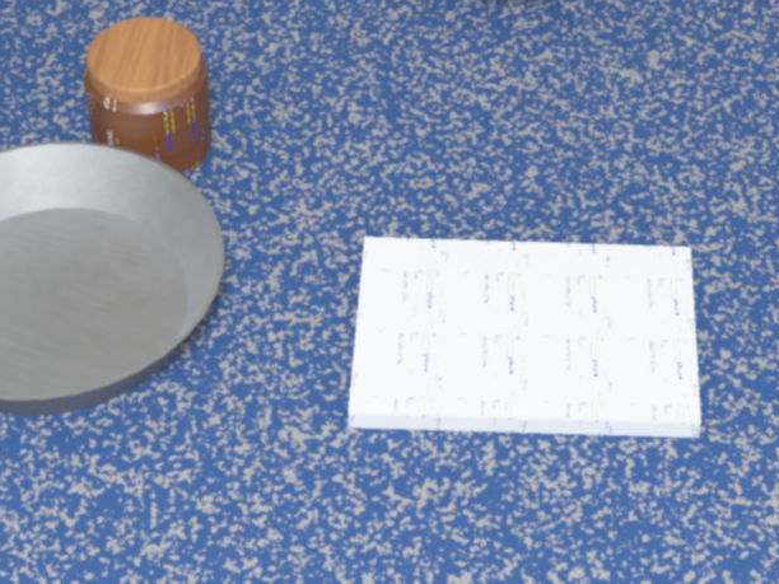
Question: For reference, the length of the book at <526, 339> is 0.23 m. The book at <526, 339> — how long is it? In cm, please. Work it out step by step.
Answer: Actual size = 23.0 cm (as stated)
No estimate is needed, so the answer is 23.0 cm.
